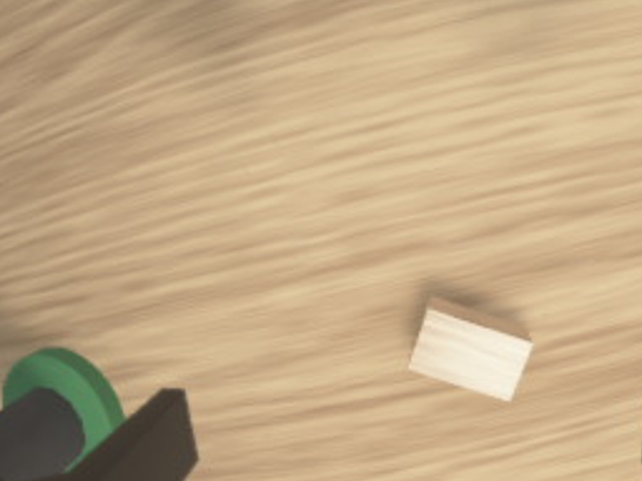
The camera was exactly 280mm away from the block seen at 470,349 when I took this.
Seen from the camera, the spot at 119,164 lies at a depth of 335mm.
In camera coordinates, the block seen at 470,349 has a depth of 280mm.
